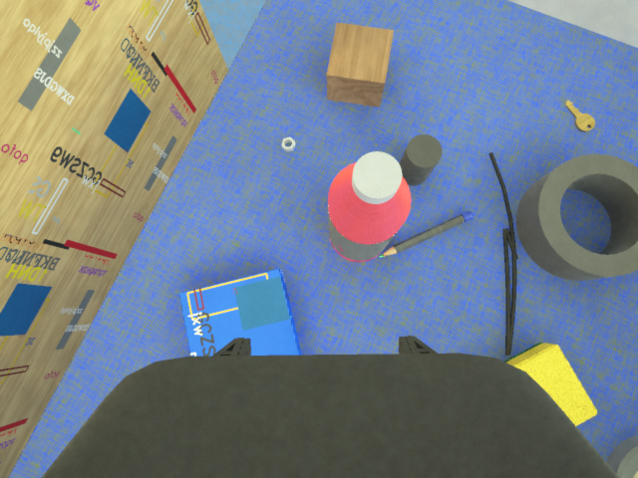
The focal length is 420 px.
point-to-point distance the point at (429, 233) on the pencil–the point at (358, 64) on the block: 183 mm
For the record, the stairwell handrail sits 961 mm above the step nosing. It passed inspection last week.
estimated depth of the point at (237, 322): 397 mm
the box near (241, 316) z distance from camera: 398 mm
